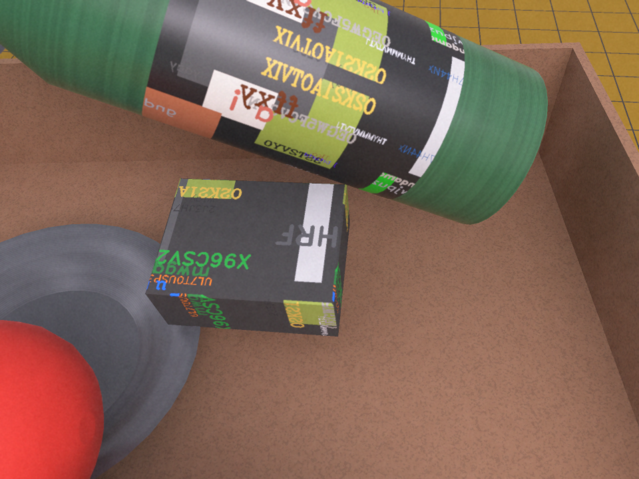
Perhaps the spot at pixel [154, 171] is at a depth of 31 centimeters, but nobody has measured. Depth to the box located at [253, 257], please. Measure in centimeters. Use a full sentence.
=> The range from the camera to the box located at [253, 257] is 24 centimeters.
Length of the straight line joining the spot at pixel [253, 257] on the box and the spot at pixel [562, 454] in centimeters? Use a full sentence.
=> Measured in 3D, the distance from the spot at pixel [253, 257] on the box to the spot at pixel [562, 454] is 15 centimeters.
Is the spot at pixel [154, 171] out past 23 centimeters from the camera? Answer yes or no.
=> yes
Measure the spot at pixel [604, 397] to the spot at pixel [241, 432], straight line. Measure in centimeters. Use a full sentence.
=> A straight line from the spot at pixel [604, 397] to the spot at pixel [241, 432] would be 16 centimeters long.
